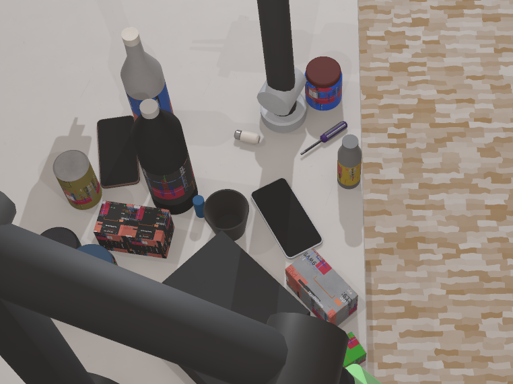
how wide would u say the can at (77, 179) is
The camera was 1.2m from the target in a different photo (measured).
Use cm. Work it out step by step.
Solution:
Depth ≈ 175.0 cm
Edge pixels: (61, 187), (94, 171)
Span in the image = √((94 - 61)² + (187 - 171)²) = 37 px
Focal length ≈ 960 px
Actual span = depth · span in the image / focal length = 175.0 · 37 / 960 = 6.7 cm
